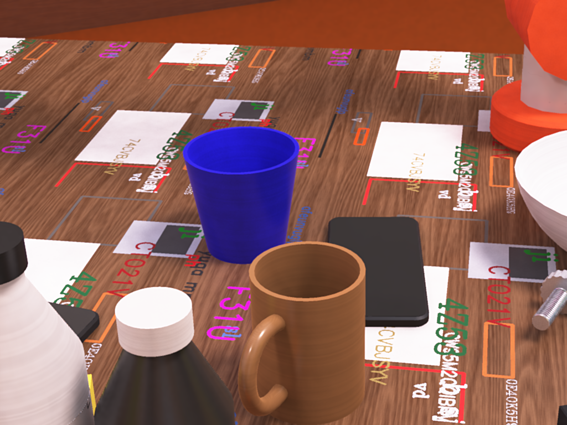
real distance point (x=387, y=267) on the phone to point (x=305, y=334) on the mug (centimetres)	17.9
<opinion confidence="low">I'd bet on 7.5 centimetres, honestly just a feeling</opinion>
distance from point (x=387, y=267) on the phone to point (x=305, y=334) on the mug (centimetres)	17.9
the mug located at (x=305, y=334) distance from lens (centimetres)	56.8
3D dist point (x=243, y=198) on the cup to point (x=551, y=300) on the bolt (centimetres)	21.8
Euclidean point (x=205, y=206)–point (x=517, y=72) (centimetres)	48.7
